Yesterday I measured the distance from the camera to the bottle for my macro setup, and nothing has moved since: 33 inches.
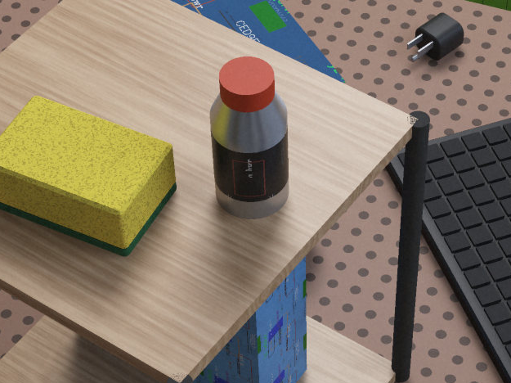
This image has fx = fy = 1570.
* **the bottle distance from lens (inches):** 33
